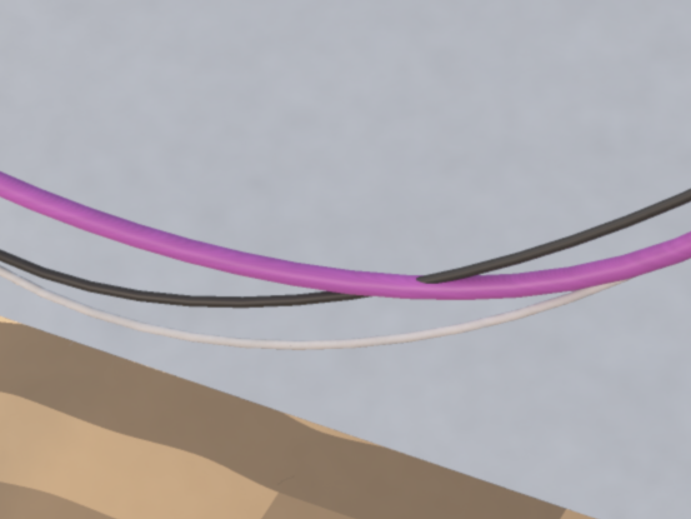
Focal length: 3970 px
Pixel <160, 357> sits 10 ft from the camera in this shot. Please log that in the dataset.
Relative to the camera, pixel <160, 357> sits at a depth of 10 ft.
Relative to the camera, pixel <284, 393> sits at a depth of 10 ft.
